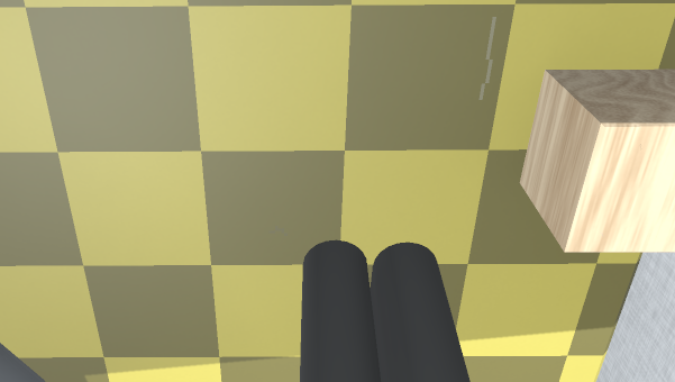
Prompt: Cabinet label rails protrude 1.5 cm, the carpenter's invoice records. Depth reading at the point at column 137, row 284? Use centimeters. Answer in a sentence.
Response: The distance from the camera to the point at column 137, row 284 is 12.6 cm.

